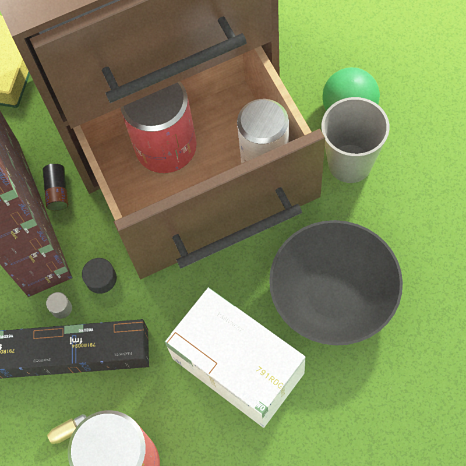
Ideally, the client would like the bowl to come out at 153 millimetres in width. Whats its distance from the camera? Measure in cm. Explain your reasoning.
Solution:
Actual size ≈ 14.0 cm
Edges: (269, 282), (402, 282)
Size in pixels = 402 - 269 = 133 px
Focal length ≈ 890 px
Distance = focal length × actual size / size in pixels = 890 × 14.0 / 133 = 93.7 cm
